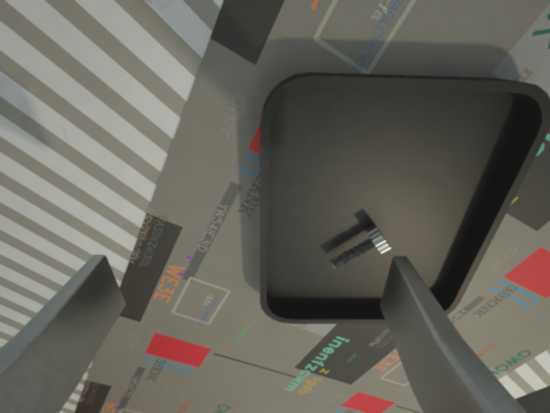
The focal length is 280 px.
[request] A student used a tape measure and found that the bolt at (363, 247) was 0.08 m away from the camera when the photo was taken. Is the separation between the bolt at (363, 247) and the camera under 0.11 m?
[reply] Yes
